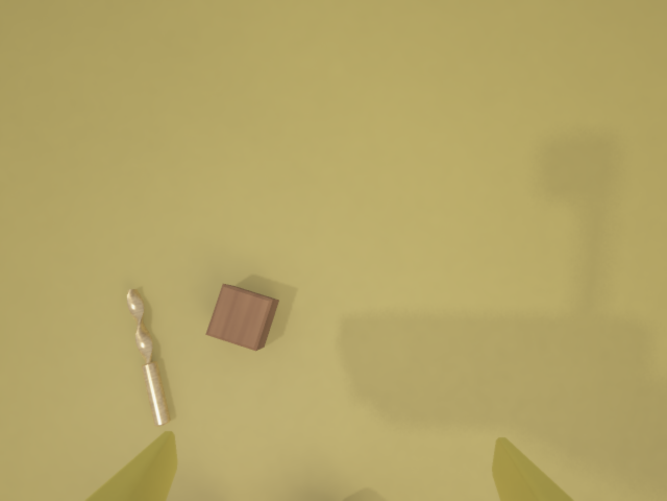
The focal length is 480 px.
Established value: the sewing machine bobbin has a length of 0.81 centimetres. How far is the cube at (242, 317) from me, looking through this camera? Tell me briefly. 23 centimetres from the camera.
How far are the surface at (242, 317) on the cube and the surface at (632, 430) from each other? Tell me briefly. Close to 21 centimetres.
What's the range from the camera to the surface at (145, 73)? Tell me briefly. Somewhere near 28 centimetres.
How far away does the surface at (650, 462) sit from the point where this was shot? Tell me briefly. About 25 centimetres.
